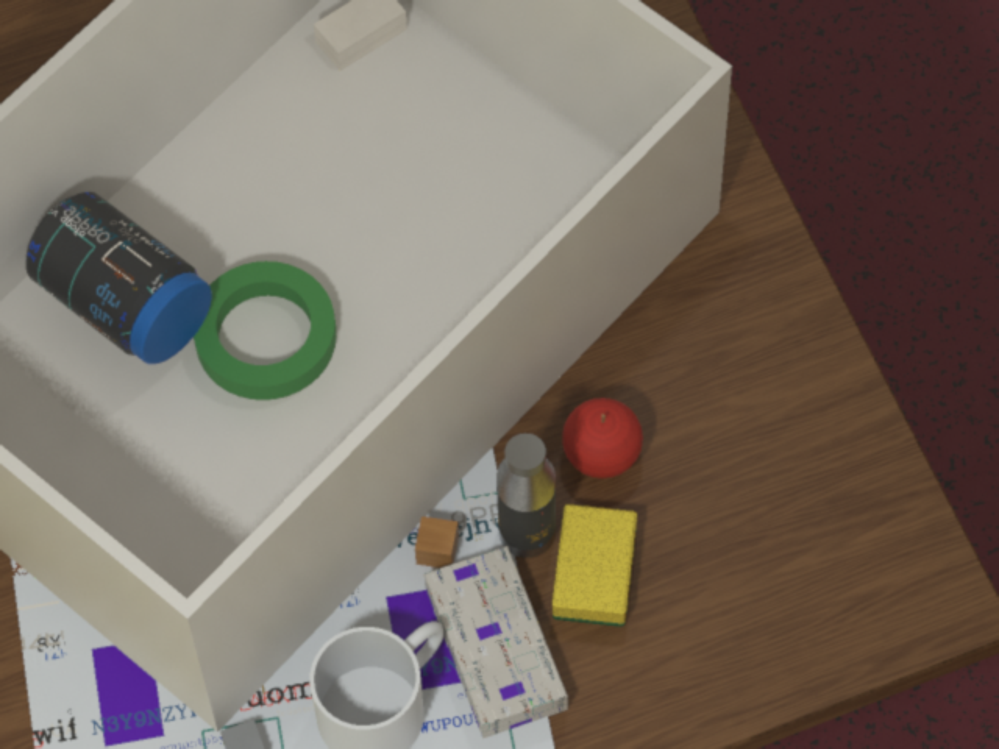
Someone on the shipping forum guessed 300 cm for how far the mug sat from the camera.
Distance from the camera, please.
241 cm.
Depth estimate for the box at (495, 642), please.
240 cm.
